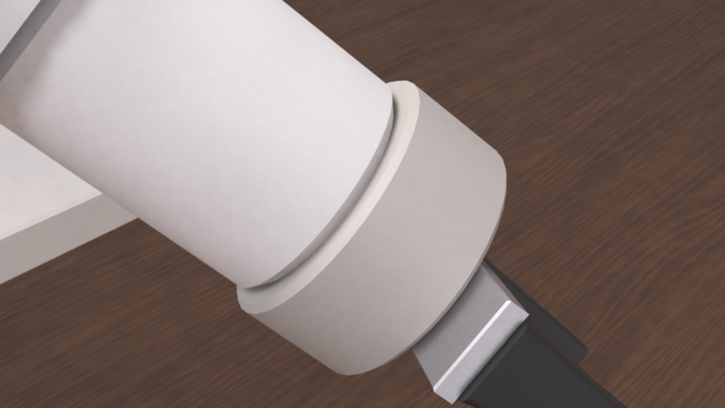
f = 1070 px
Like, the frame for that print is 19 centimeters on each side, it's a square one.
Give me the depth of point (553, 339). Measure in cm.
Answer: Around 30.6 centimeters.
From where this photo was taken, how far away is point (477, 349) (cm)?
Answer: Estimated at 21.4 centimeters.
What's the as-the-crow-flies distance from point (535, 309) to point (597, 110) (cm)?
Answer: About 228 centimeters.
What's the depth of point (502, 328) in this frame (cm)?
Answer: 21.4 centimeters, roughly.
